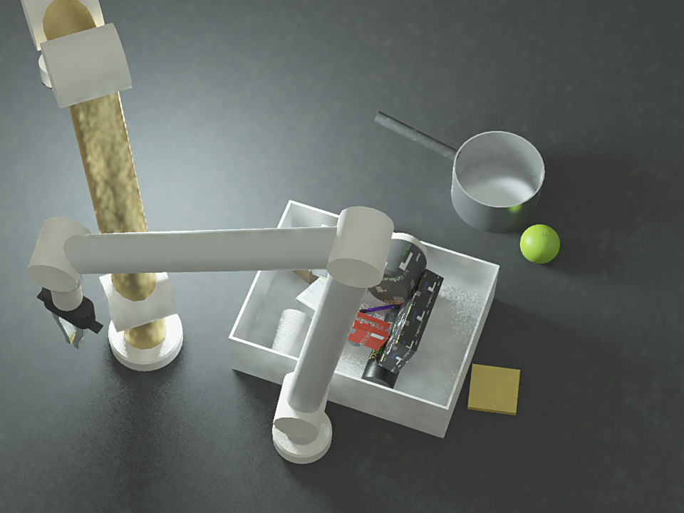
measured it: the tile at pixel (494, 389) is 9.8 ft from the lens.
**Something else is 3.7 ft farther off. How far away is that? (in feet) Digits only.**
13.5

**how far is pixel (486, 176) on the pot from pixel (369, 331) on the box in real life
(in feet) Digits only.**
1.5

